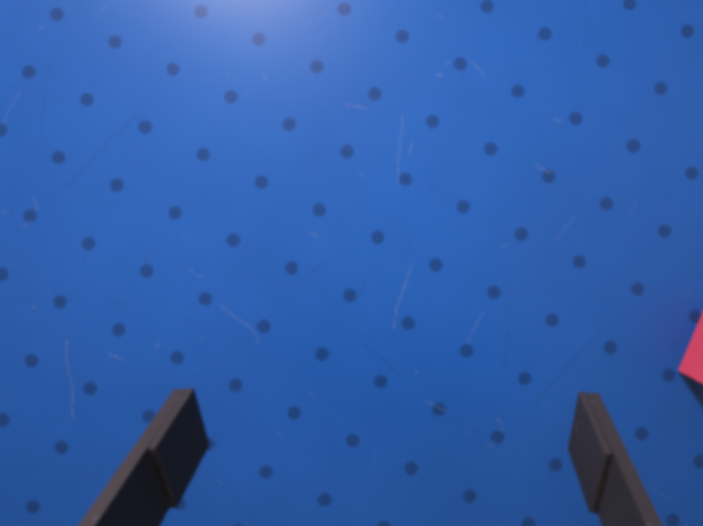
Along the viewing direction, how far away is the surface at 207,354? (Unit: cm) The camera sees the surface at 207,354 at a depth of 17.9 cm.
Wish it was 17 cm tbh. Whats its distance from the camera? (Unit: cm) The camera is separated from the surface at 207,354 by 17.9 cm.
